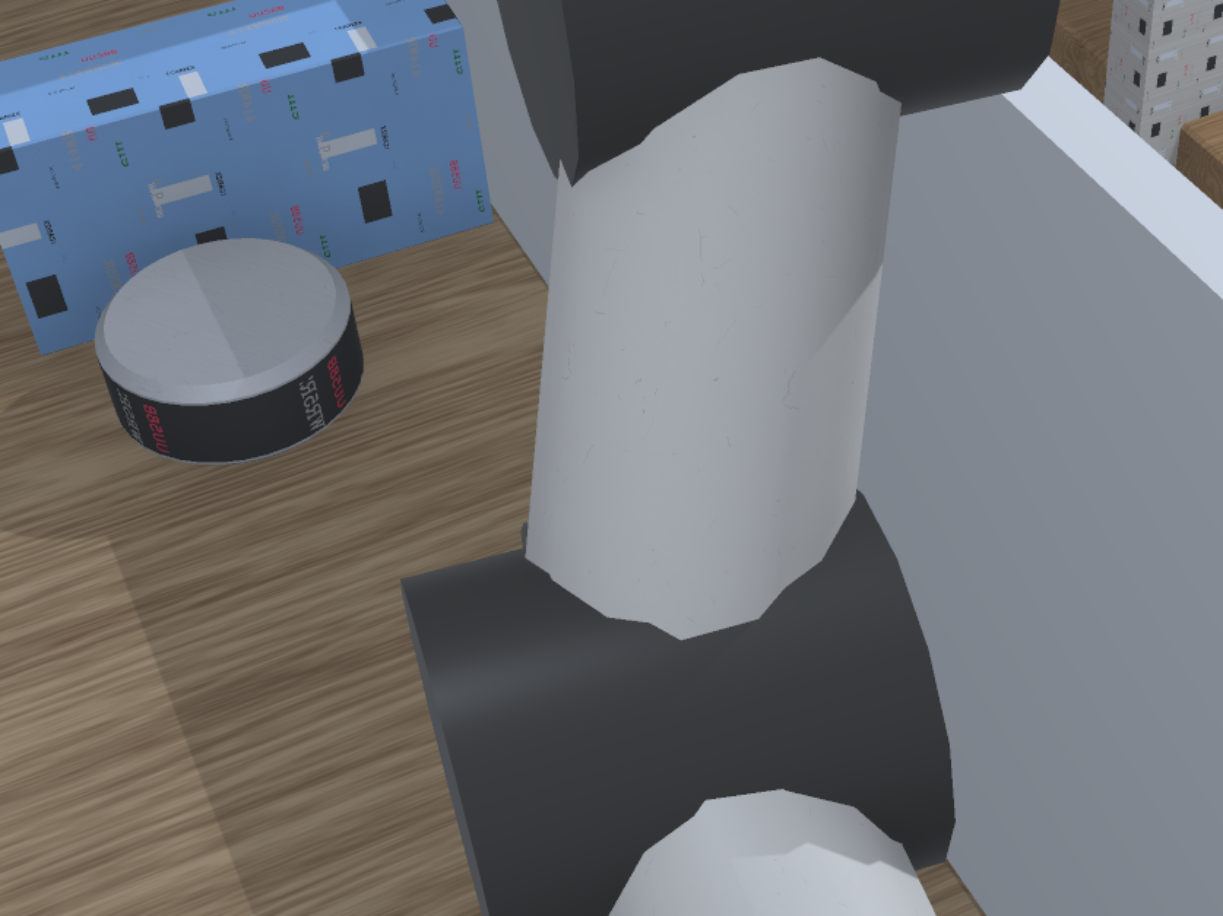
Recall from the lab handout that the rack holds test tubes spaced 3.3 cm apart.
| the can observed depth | 67.5 cm |
